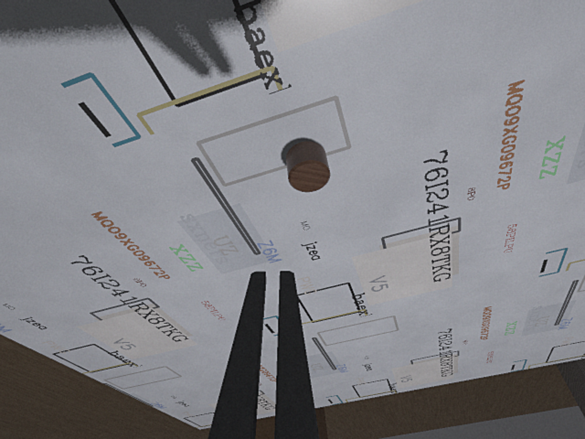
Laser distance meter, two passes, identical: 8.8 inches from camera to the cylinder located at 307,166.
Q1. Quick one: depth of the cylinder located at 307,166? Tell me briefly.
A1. From what you told me, 8.8 inches.

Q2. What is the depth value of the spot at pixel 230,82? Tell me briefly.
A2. Depth: 8 inches.

